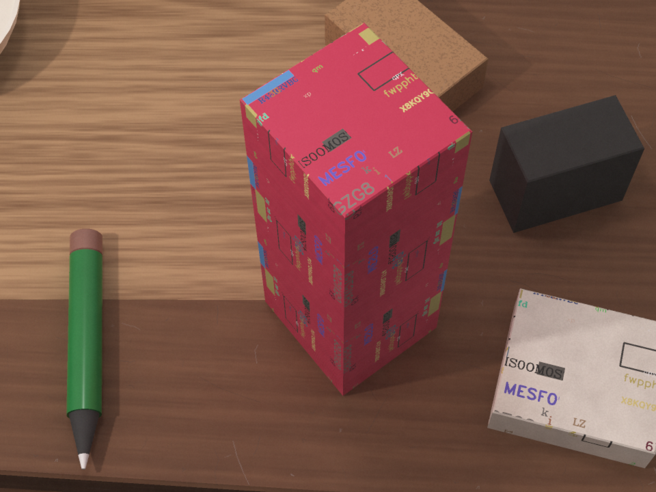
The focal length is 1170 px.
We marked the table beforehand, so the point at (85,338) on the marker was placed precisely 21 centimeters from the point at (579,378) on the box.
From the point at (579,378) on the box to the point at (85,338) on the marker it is 21 centimeters.
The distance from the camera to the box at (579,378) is 48.8 centimeters.
